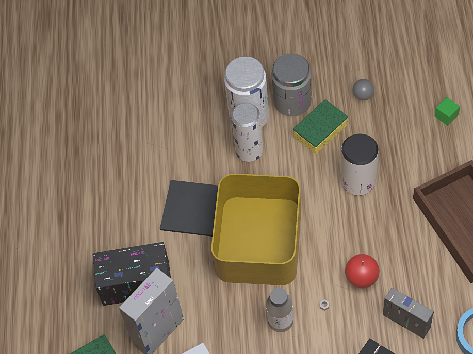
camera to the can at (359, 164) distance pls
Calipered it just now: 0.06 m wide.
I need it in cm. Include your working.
Physical size ~ 6.0 cm (your figure)
Edge pixels: (341, 164), (376, 165)
Size in pixels = sqrt((376 - 341)**2 + (165 - 164)**2) = 35 px
Focal length ~ 1140 px
Depth = focal length * physical size / size in pixels = 1140 * 6.0 / 35 = 195.4 cm
